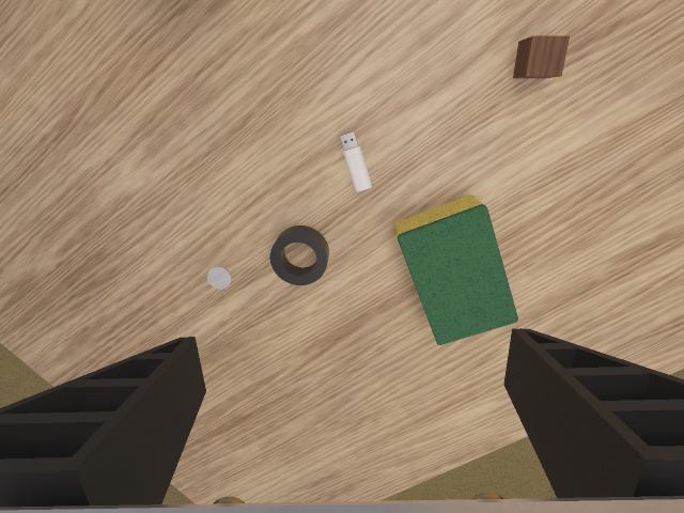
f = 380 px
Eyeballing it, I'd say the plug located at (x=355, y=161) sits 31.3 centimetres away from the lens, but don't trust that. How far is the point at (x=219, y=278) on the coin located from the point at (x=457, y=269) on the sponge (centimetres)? 21.7 centimetres
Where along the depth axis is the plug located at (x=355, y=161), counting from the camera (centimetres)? 30.5 centimetres
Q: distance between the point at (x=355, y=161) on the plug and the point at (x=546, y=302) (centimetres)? 22.3 centimetres
